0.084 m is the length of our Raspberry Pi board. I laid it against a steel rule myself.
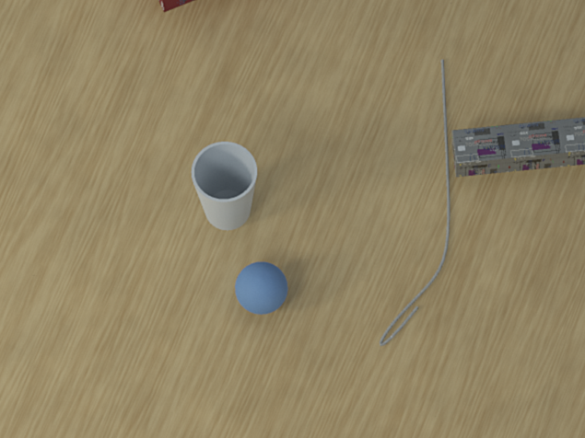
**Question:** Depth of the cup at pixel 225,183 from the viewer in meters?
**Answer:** 5.17 m

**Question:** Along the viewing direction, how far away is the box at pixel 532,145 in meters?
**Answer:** 5.15 m

